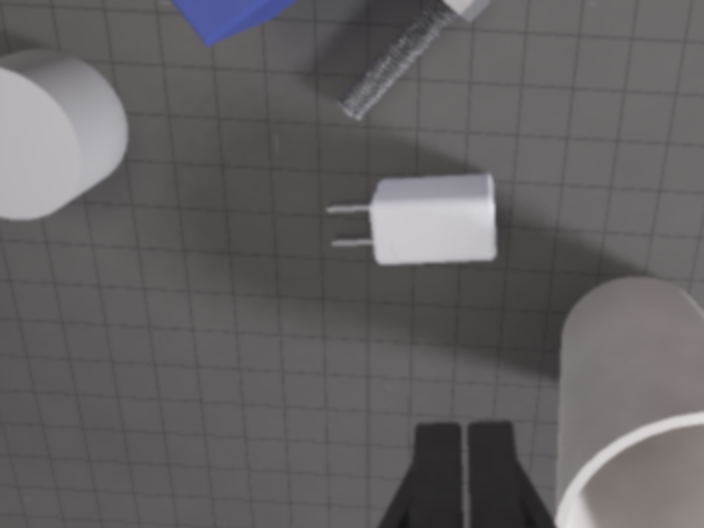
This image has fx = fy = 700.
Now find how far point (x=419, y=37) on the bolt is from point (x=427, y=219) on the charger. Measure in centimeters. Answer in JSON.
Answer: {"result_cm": 5.8}
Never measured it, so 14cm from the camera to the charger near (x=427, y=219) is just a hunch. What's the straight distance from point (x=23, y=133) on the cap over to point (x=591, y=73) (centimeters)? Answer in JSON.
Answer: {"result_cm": 18.1}
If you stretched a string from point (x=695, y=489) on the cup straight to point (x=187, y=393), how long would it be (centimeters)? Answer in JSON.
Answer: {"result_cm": 20.1}
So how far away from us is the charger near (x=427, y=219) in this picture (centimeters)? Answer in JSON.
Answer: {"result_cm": 22.5}
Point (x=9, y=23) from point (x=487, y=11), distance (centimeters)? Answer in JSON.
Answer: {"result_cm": 16}
